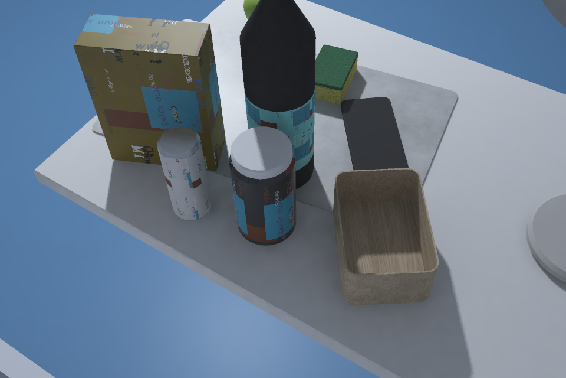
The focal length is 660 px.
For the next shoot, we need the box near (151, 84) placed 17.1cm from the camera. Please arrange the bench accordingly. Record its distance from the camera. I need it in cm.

82.8

